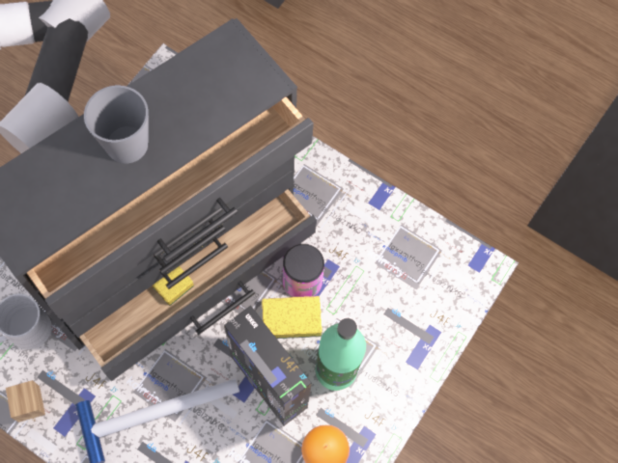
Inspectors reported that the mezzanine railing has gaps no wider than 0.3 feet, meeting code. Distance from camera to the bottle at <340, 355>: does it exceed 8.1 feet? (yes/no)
no

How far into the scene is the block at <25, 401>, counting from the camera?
5.2 feet

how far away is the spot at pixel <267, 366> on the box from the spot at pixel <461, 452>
4.2 feet

